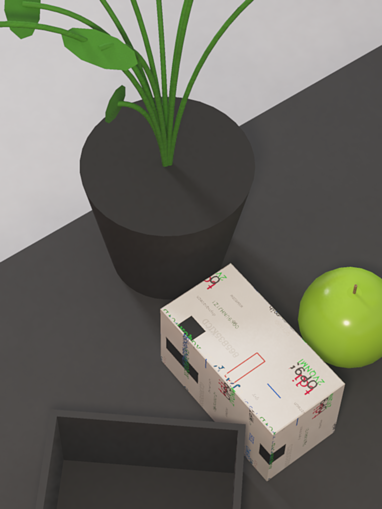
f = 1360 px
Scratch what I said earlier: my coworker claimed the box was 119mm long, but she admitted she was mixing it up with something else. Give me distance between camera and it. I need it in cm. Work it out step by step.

True span ≈ 15.3 cm
Edge pixels: (184, 293), (316, 444)
Apparent span = √((316 - 184)² + (444 - 293)²) = 201 px
Depth = focal length × true span / apparent span = 1360 × 15.3 / 201 = 103.5 cm
